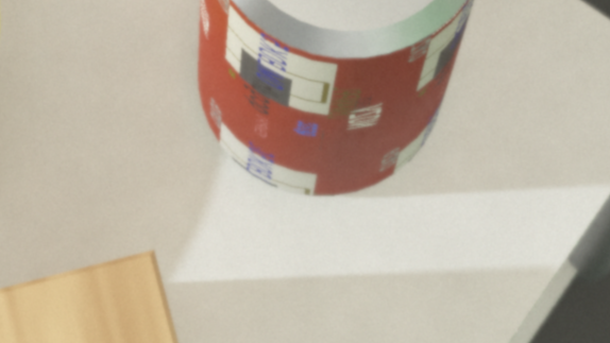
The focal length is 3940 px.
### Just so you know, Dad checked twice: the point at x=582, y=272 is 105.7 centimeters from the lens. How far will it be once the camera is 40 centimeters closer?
65.7 centimeters

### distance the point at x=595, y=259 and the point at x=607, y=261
0.5 centimeters

